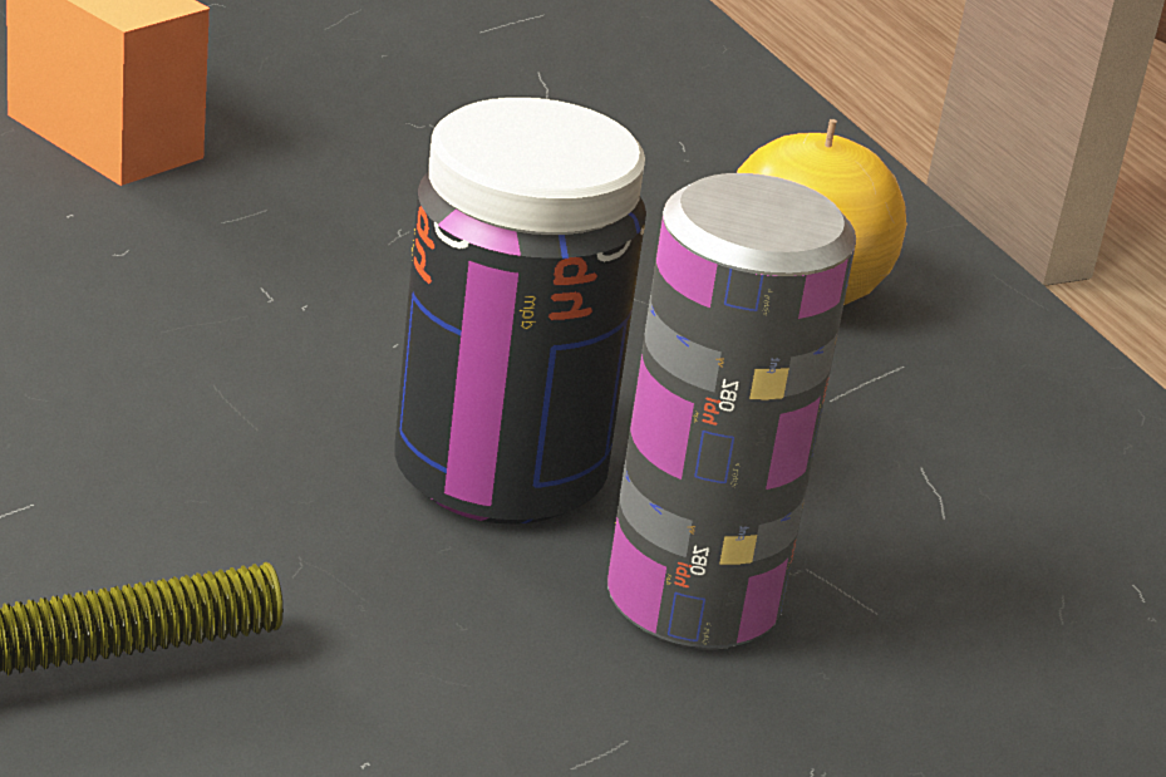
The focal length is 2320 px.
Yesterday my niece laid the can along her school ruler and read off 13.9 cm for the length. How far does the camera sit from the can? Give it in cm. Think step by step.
Physical span = 13.9 cm (from the question)
Edge pixels: (676, 644), (769, 176)
Span in the image = sqrt((769 - 676)^2 + (644 - 176)^2) = 477 px
Depth = focal length * physical span / span in the image = 2320 * 13.9 / 477 = 67.6 cm
